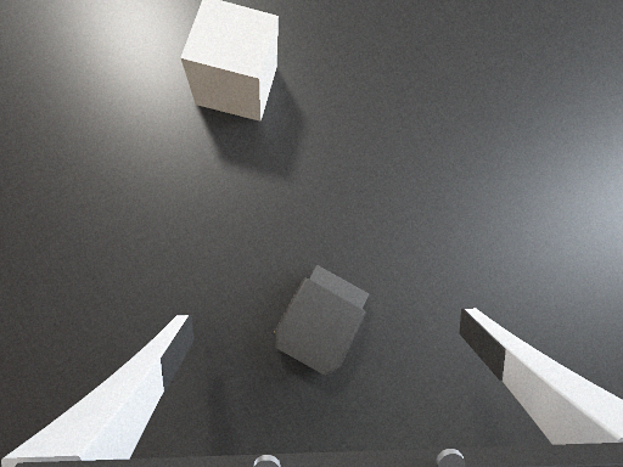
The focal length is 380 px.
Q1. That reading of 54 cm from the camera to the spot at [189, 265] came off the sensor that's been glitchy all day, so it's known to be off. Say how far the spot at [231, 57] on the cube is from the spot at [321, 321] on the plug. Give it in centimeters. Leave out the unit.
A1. 12

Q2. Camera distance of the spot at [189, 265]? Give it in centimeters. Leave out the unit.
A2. 17

